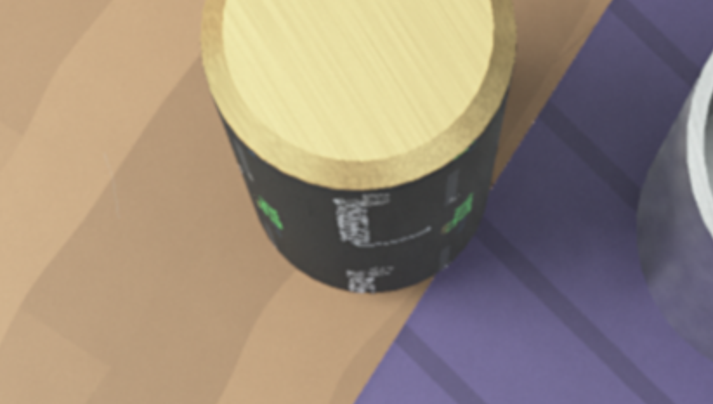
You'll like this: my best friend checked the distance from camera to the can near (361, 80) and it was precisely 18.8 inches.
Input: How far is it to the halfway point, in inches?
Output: 9.4 inches
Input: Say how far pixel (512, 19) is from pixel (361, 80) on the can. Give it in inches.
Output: 1.4 inches
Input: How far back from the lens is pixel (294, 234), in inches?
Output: 22.4 inches
